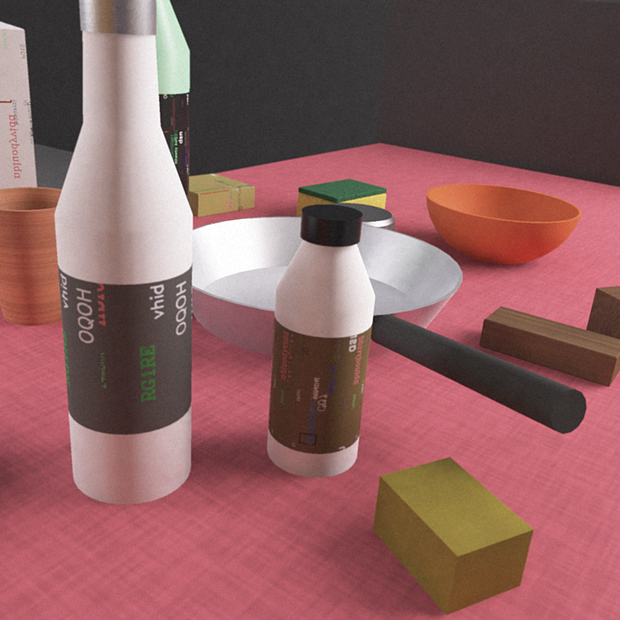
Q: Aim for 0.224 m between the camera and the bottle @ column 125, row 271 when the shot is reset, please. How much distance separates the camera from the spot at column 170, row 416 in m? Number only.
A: 0.338
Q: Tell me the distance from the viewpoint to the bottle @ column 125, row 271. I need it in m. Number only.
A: 0.299
